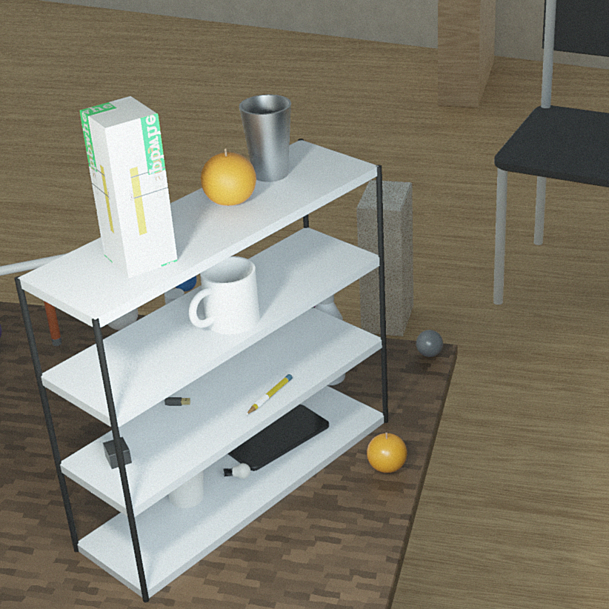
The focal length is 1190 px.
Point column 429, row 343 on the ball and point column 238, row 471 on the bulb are 0.44 metres apart.
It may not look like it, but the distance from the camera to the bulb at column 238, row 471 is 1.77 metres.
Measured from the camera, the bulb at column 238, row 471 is 1.77 metres away.
